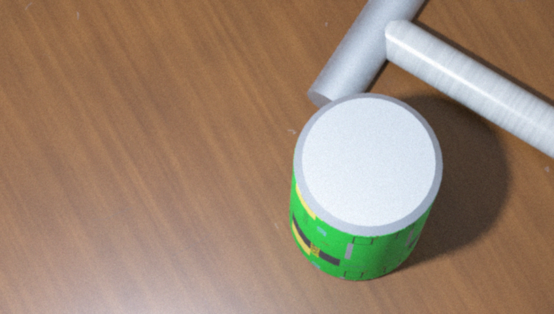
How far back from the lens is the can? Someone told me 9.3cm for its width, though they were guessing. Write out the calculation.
Actual span: about 7.1 cm
Opposite edges: (292, 178), (435, 194)
Apparent span = sqrt((435 - 292)^2 + (194 - 178)^2) = 144 px
Focal length: about 1610 px
Depth = focal length * actual span / apparent span = 1610 * 7.1 / 144 = 79.4 cm
